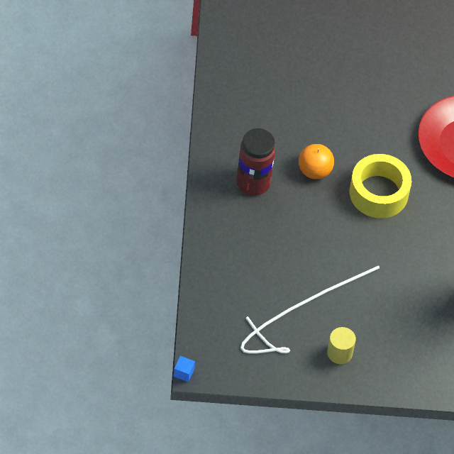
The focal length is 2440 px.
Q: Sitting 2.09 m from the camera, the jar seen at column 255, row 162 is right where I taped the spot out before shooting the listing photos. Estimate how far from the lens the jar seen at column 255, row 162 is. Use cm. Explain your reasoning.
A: Distance from the camera ~ 209.0 cm (given)
Answer: 209.0 cm
